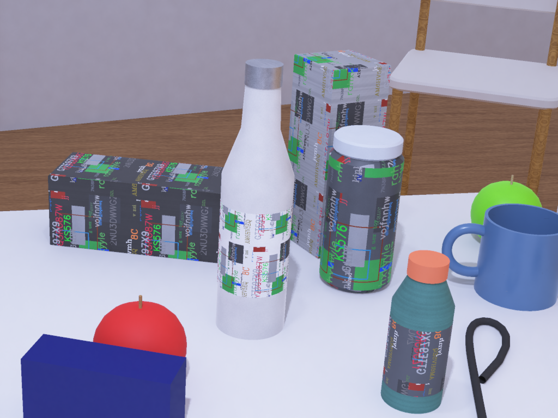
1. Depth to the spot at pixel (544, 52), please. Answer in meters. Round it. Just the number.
4.49
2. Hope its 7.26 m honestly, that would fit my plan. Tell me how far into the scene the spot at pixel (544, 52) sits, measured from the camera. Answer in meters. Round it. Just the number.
4.49
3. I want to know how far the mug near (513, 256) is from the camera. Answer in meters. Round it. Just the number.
0.88
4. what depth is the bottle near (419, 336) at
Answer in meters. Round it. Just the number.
0.7
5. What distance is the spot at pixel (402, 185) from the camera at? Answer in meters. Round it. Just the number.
3
